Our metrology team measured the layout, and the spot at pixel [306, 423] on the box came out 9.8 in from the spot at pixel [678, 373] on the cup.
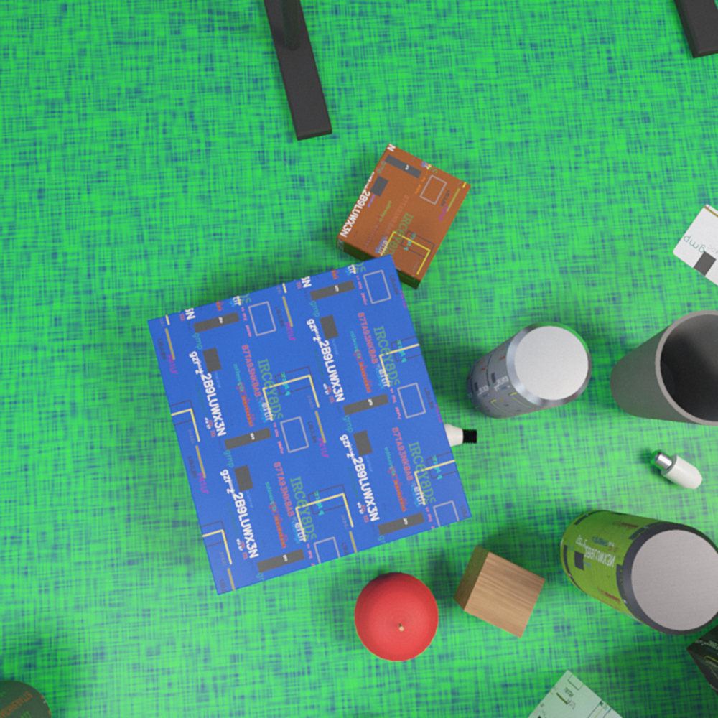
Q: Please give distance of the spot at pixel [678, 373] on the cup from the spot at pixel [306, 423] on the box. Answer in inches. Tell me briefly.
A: 9.8 in
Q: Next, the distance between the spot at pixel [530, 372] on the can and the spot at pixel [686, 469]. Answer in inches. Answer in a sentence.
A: I get 6.5 in.
